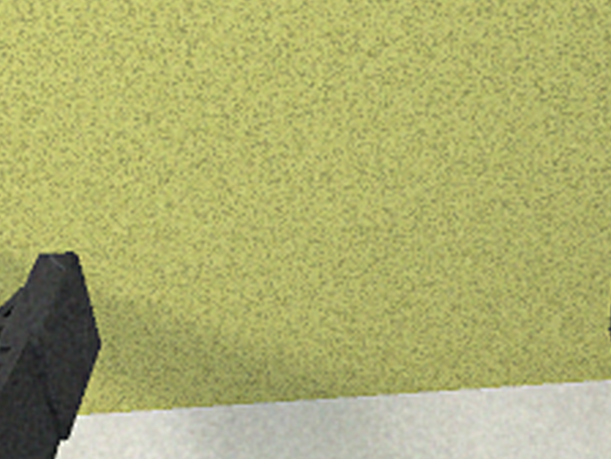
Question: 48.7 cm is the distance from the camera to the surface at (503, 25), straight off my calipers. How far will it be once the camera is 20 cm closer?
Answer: 28.7 cm

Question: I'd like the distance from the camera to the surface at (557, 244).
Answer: 60.2 cm

